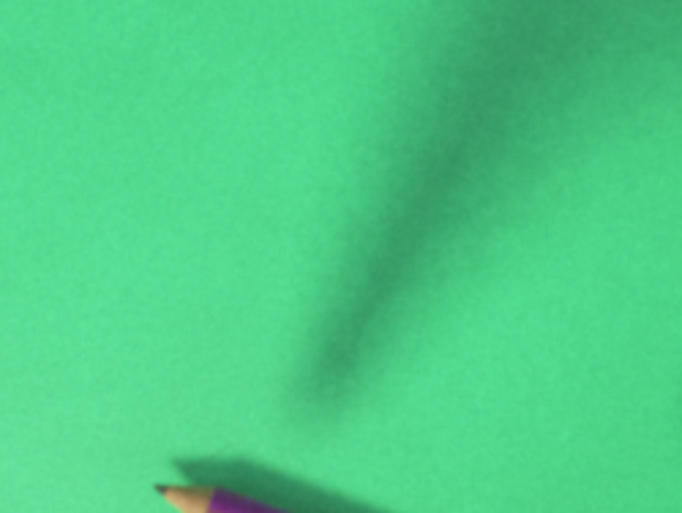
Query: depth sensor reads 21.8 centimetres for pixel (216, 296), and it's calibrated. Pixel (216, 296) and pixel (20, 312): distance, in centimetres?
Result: 5
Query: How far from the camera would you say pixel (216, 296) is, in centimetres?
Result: 21.8
